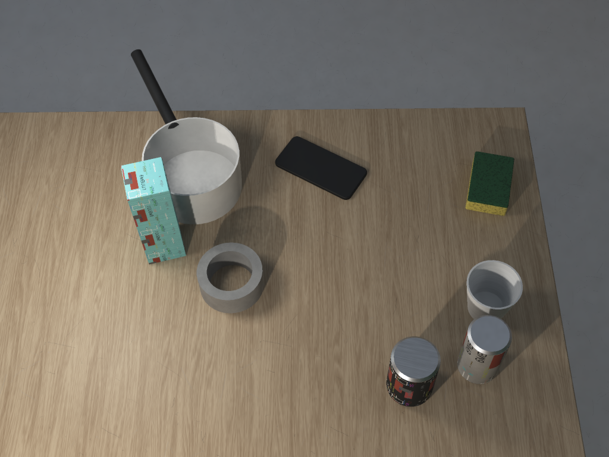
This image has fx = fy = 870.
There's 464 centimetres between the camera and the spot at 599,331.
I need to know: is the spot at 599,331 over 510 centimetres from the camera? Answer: nope
